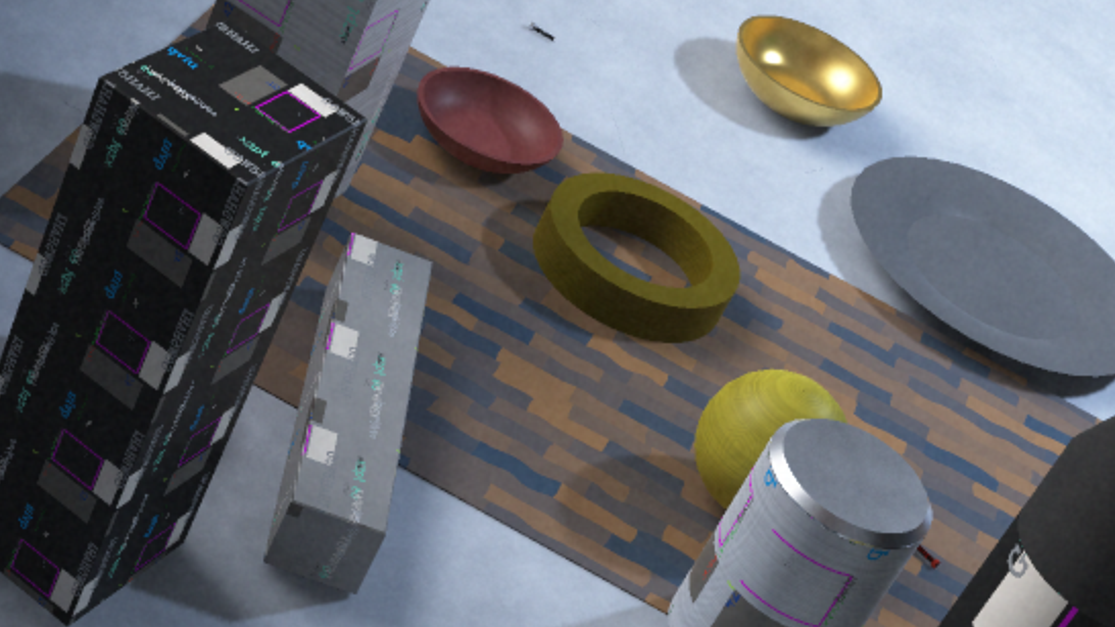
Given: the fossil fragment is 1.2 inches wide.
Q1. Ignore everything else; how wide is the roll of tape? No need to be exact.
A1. 4 inches wide.

